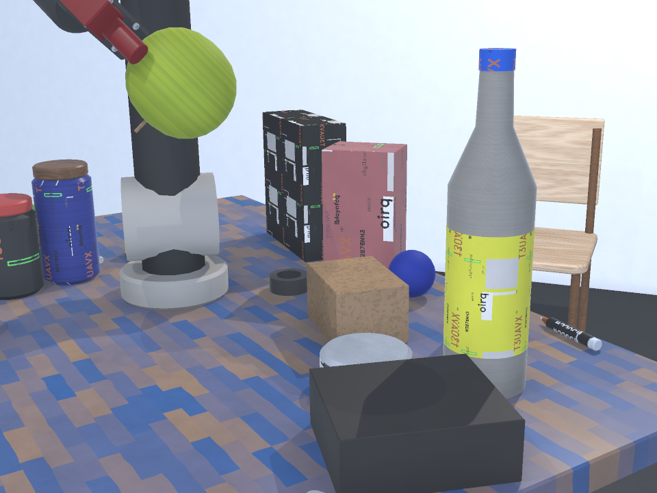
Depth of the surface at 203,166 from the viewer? The z-distance from the camera to the surface at 203,166 is 427.4 cm.
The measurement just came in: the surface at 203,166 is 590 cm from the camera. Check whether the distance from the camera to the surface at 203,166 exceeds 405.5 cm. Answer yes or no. yes
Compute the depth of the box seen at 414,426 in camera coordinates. The depth of the box seen at 414,426 is 80.6 cm.
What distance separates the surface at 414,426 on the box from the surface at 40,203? A string stretched from the surface at 414,426 on the box to the surface at 40,203 would measure 86.8 cm.
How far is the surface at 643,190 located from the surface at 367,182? In the real scene, the surface at 643,190 and the surface at 367,182 are separated by 386 cm, point to point.
